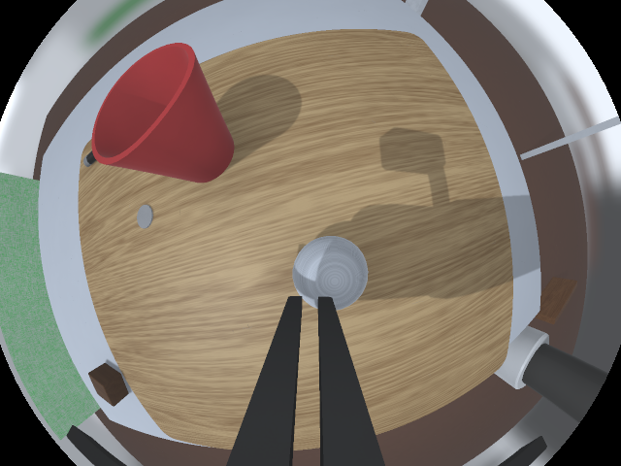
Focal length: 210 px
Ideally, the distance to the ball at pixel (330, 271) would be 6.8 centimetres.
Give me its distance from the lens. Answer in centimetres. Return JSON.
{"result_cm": 9.4}

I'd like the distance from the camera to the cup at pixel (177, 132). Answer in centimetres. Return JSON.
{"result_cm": 6.6}

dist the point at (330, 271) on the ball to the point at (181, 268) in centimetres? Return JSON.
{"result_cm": 11.7}

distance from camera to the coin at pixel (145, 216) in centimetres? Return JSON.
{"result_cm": 13.5}

